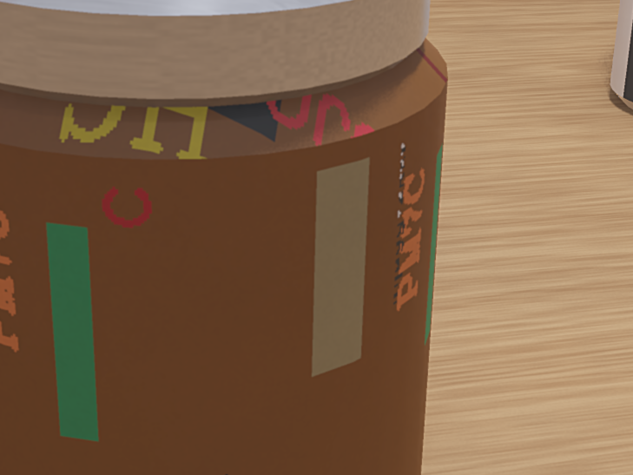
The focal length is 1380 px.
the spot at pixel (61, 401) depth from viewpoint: 196 millimeters
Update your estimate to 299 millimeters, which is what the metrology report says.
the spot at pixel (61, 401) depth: 299 millimeters
